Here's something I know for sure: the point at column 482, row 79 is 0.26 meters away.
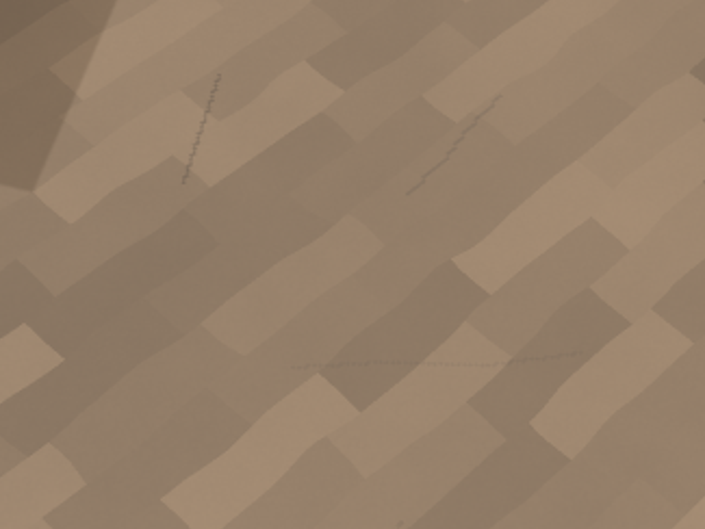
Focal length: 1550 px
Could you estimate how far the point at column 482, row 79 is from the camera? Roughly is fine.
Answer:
0.26 meters
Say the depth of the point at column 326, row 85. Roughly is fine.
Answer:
0.26 meters
